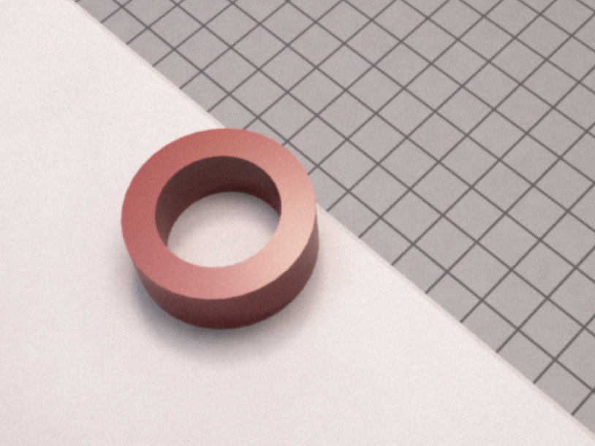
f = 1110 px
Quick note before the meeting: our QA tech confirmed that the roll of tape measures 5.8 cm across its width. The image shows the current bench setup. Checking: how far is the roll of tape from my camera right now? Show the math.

Physical size ≈ 5.8 cm (from the question)
Endpoints: (133, 264), (313, 192)
Size in the image = √((313 - 133)² + (264 - 192)²) = 194 px
Depth = focal length × physical size / size in the image = 1110 × 5.8 / 194 = 33.2 cm
